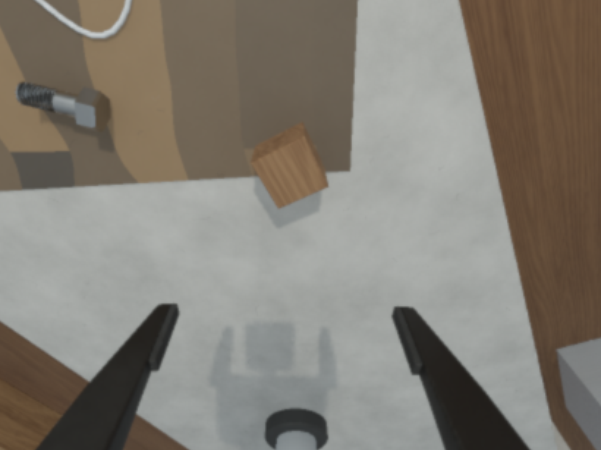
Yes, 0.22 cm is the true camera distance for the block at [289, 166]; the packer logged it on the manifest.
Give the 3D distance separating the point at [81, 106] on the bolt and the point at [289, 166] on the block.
around 0.14 metres

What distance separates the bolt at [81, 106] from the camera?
around 0.202 metres

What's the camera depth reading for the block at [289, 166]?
0.22 cm can't be right. It looks like about 0.218 metres.

